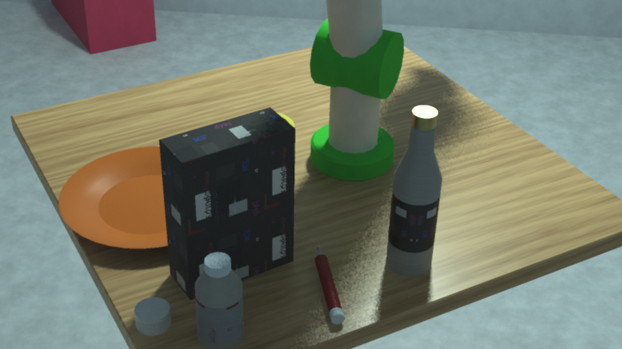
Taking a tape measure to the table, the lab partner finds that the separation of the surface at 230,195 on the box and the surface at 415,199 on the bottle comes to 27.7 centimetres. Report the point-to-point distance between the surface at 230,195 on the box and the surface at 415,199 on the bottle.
The straight-line distance between the surface at 230,195 on the box and the surface at 415,199 on the bottle is 27.7 centimetres.
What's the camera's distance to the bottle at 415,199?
Along the camera's viewing axis, the bottle at 415,199 is 136.6 centimetres out.
